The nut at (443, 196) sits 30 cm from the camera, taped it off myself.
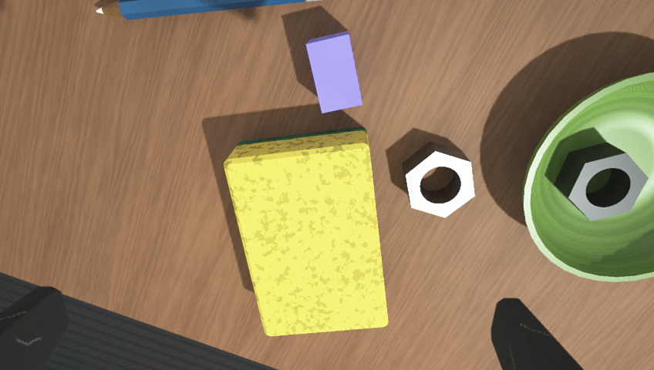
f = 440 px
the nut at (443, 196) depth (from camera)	30 cm
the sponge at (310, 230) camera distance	28.2 cm
